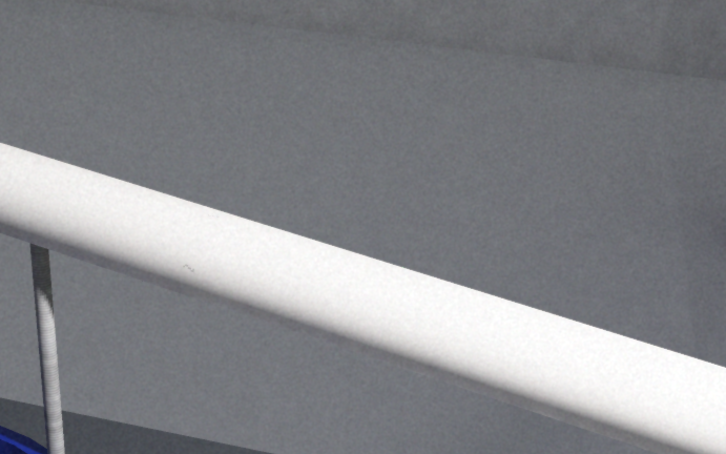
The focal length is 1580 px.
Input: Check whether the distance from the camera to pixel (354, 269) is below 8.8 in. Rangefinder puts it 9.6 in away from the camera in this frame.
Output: No
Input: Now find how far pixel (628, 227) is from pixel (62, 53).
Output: Pixel (62, 53) and pixel (628, 227) are 76.4 in apart.
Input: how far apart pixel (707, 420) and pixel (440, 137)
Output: Between pixel (707, 420) and pixel (440, 137), the distance is 146.5 in.
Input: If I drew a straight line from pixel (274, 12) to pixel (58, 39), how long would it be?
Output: Between pixel (274, 12) and pixel (58, 39), the distance is 26.2 in.
